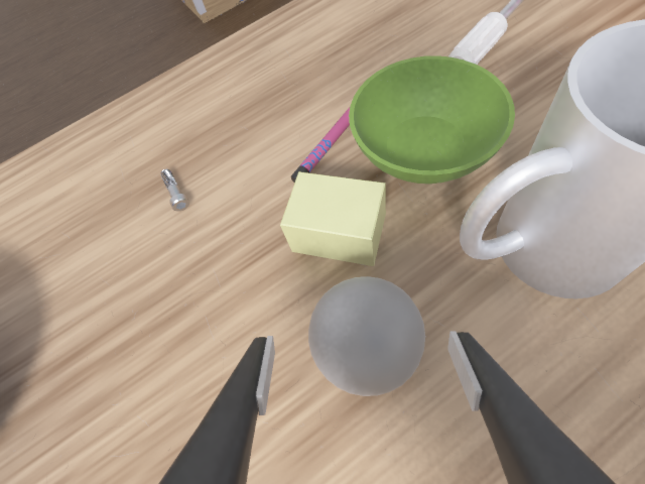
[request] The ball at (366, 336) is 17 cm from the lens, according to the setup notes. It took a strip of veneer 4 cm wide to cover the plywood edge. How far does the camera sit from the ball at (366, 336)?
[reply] From what you told me, 17 cm.
